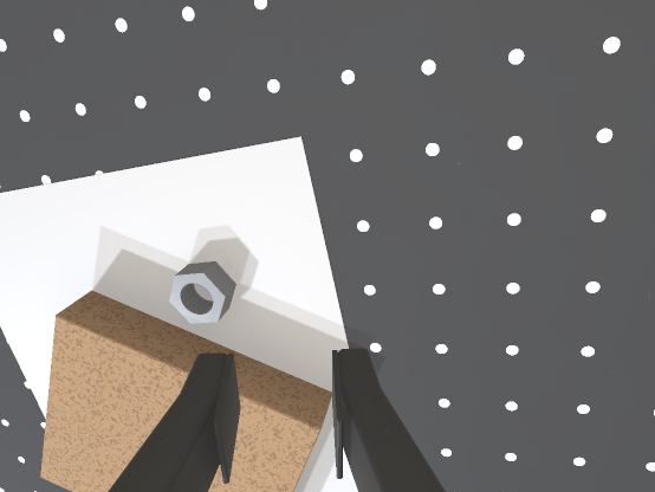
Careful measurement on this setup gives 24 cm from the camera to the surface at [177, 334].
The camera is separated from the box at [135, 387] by 23.1 cm.
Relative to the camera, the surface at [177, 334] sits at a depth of 24 cm.
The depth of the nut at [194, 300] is 23 cm.
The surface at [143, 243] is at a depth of 23.1 cm.
